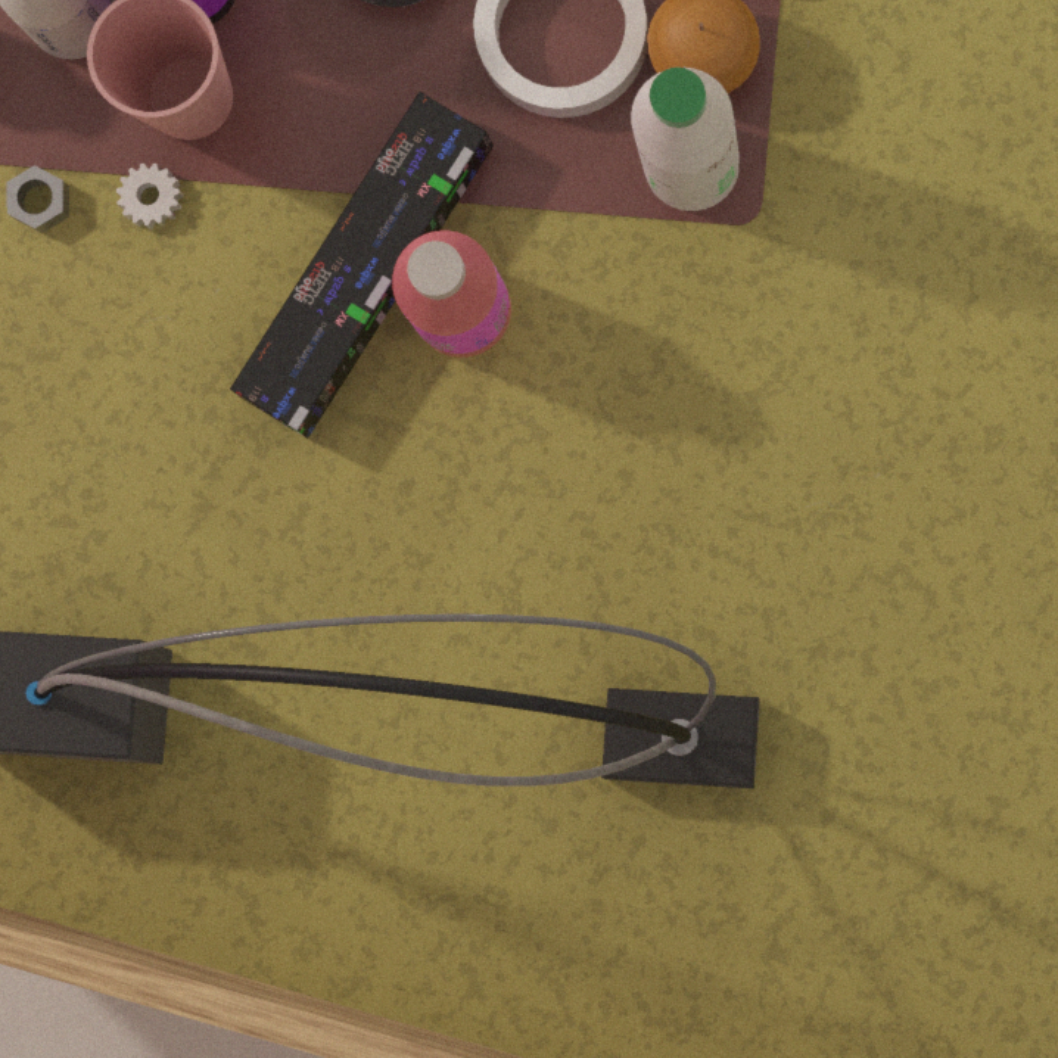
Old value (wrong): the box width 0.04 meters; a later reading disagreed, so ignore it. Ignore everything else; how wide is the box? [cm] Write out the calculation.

Depth ≈ 187.6 cm
Edge pixels: (324, 239), (391, 282)
Size in the image = sqrt((391 - 324)^2 + (282 - 239)^2) = 80 px
Focal length ≈ 3300 px
Actual size = depth * size in the image / focal length = 187.6 * 80 / 3300 = 4.5 cm
